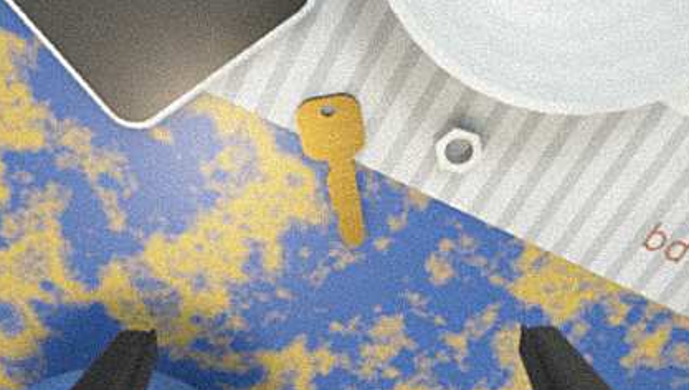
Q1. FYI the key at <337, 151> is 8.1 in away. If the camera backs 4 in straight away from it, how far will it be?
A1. 12.1 in

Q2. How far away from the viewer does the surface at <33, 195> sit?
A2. ~8.5 in

